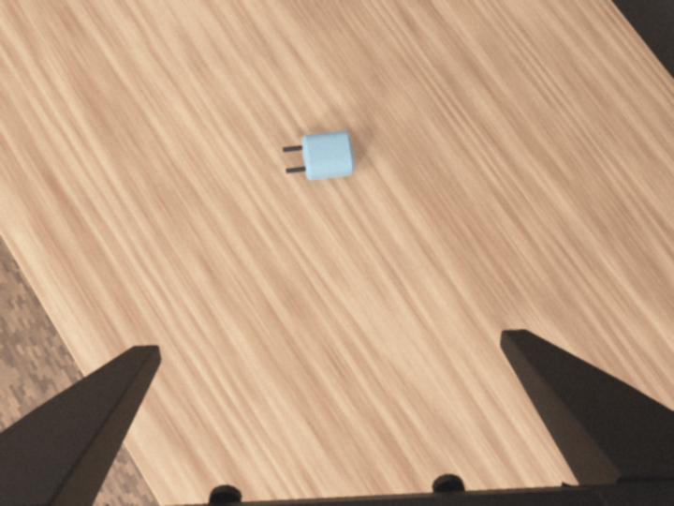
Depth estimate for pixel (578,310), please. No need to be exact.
40 cm

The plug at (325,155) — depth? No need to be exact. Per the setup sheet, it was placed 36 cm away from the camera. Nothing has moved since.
36 cm

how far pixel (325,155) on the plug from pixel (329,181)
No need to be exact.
3 cm

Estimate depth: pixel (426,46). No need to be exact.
41 cm

